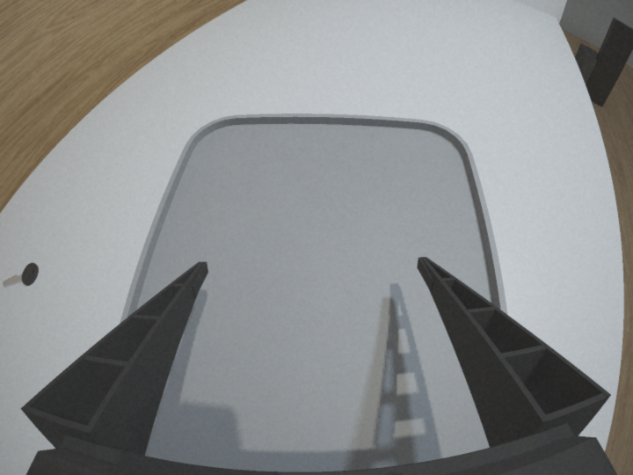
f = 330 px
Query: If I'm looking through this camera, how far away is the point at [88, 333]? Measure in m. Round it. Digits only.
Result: 0.17
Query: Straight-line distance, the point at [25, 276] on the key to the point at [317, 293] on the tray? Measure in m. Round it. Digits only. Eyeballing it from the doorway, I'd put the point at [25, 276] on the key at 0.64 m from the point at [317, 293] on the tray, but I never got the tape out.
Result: 0.25
